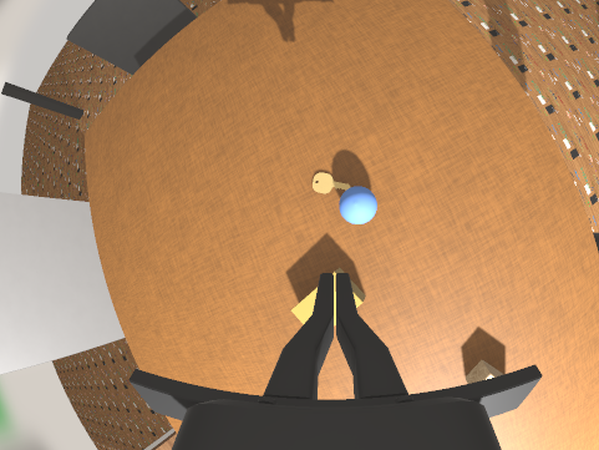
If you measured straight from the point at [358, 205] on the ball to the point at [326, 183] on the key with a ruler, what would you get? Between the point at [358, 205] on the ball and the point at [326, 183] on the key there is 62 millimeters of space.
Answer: 62 millimeters
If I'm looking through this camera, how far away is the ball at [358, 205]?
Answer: 259 millimeters
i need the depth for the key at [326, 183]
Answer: 308 millimeters
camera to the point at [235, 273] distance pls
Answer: 352 millimeters
